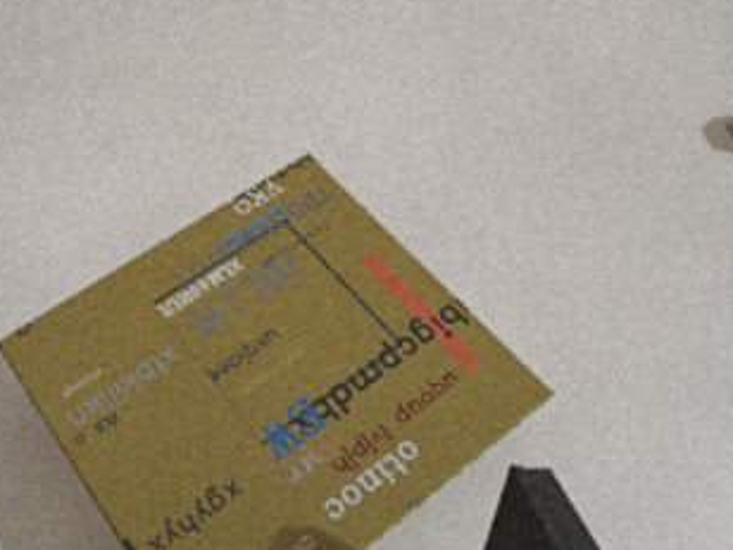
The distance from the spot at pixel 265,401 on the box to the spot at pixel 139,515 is 0.032 meters.
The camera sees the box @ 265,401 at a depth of 0.122 meters.
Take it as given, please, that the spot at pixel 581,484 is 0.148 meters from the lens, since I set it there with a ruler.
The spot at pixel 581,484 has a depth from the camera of 0.148 meters.
